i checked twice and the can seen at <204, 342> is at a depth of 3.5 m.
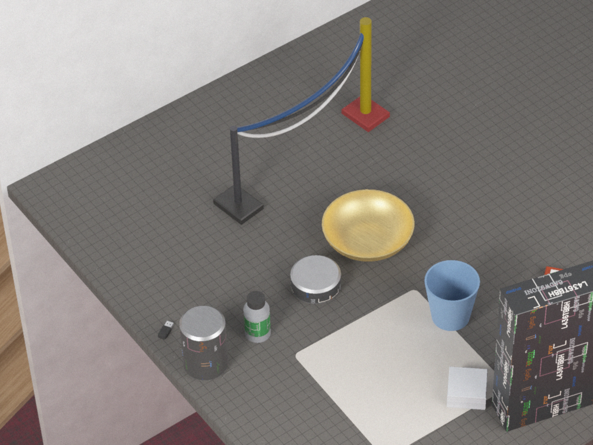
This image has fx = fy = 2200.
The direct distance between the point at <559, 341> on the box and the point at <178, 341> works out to 0.7 m.
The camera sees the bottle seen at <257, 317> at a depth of 3.6 m.
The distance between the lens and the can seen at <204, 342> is 3.5 m.
